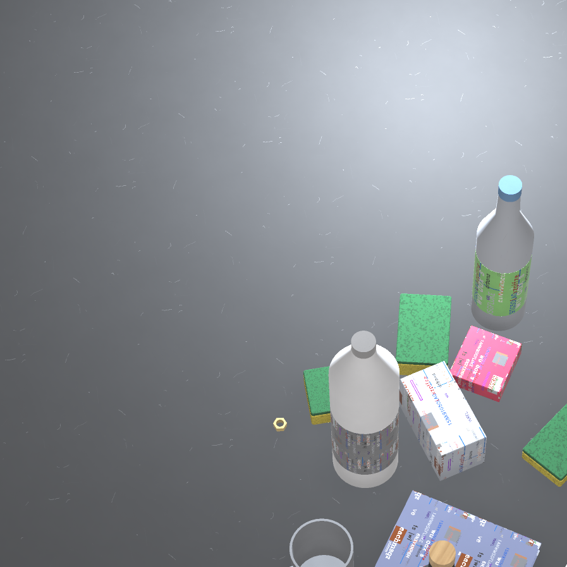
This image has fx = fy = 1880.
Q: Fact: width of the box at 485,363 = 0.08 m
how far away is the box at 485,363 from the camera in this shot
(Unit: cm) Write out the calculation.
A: Physical span: about 8.0 cm (given)
Endpoints: (459, 351), (511, 374)
Span in pixels = sqrt((511 - 459)^2 + (374 - 351)^2) = 57 px
Distance from the camera = focal length * physical span / span in pixels = 1880 * 8.0 / 57 = 263.9 cm
